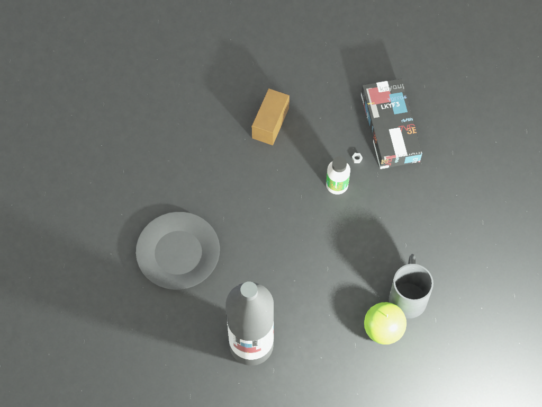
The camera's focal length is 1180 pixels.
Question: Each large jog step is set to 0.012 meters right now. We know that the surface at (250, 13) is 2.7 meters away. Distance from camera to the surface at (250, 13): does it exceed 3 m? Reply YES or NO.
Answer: NO

